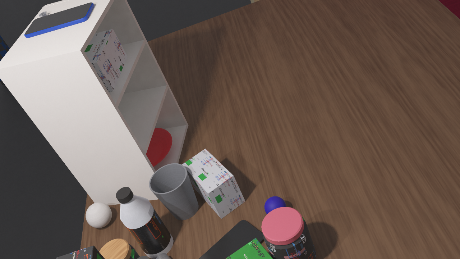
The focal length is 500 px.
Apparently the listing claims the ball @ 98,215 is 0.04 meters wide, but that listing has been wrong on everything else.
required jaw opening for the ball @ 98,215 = 0.055 meters.
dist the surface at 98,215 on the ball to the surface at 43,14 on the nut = 0.441 meters.
